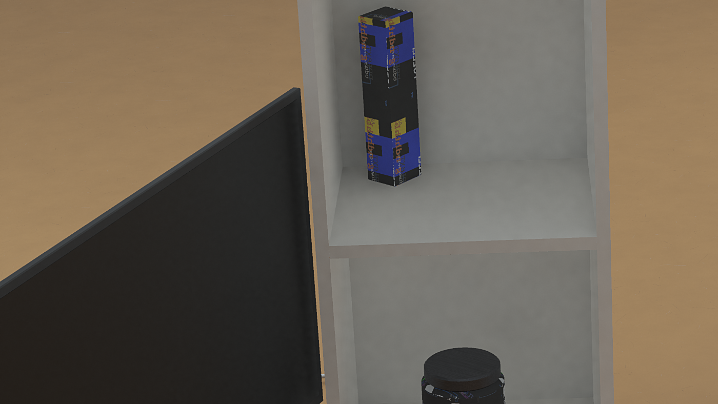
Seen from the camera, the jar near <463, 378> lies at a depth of 2.3 metres.
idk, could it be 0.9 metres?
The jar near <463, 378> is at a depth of 2.3 metres.
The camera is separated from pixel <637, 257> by 2.9 metres.
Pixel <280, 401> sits 2.2 metres from the camera.
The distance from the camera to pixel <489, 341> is 2.5 metres.
